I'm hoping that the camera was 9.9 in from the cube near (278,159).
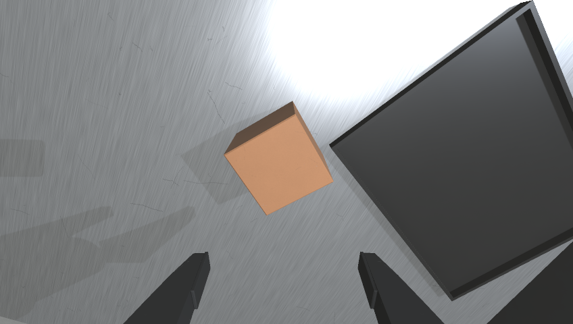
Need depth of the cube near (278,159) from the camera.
About 7.1 in.
